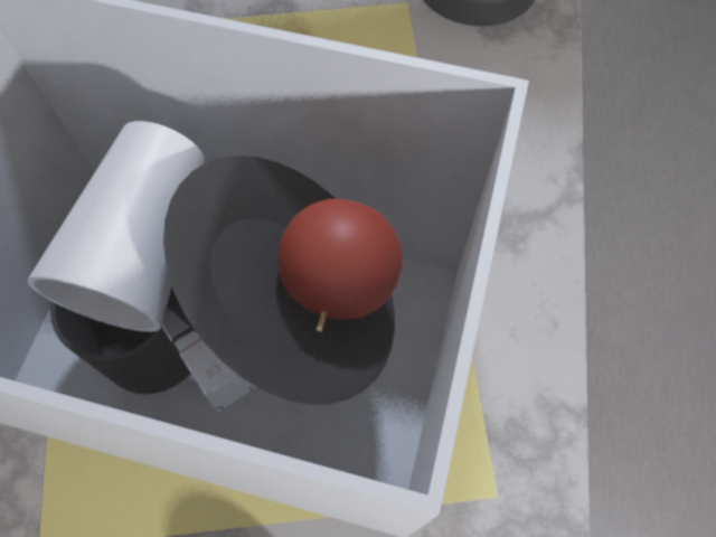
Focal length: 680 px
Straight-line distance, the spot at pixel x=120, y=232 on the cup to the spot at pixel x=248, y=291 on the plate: 69mm.
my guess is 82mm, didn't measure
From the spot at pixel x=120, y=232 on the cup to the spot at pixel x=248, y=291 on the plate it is 69mm.
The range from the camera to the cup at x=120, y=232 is 324mm.
